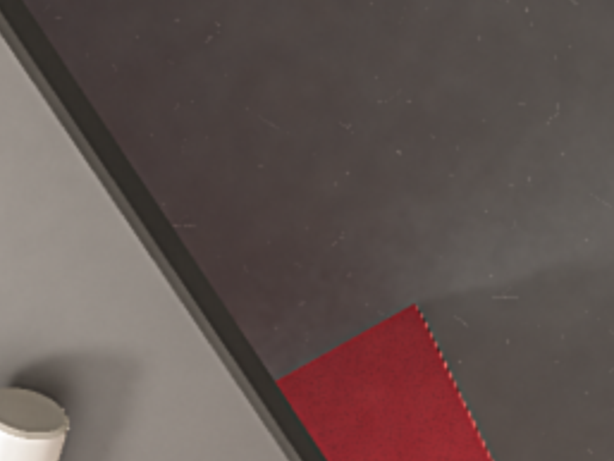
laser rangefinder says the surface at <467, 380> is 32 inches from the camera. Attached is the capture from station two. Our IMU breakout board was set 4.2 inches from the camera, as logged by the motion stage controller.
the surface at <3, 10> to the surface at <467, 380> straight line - 26.3 inches
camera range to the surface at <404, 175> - 29.9 inches
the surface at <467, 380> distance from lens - 32 inches
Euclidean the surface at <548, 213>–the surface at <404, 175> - 3.7 inches
